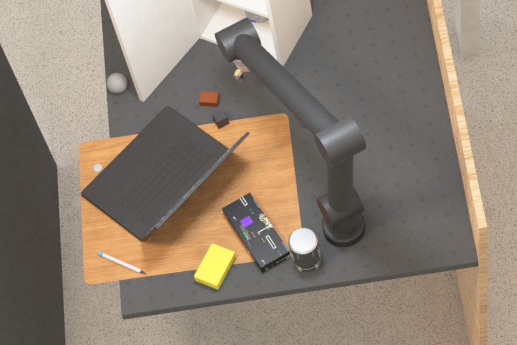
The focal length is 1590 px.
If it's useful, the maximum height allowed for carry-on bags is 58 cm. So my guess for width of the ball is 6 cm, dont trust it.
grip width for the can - 7 cm.
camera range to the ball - 433 cm.
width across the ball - 5 cm.
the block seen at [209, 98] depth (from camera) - 430 cm.
